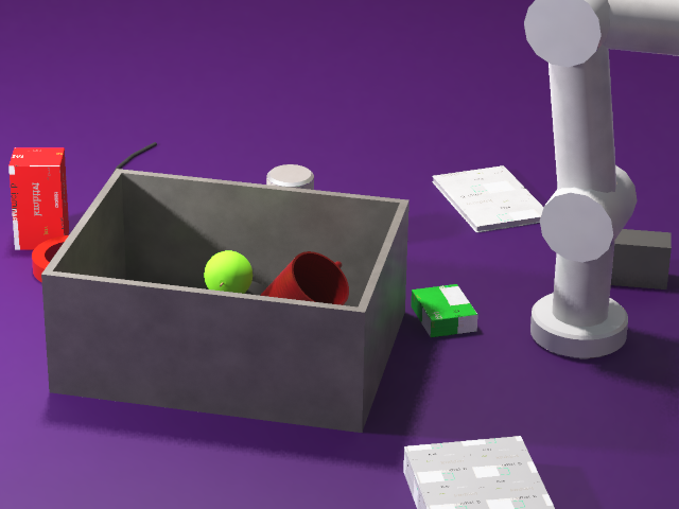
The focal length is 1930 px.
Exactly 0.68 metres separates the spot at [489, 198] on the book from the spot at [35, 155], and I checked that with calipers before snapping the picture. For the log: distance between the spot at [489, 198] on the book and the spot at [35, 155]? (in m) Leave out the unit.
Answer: 0.68
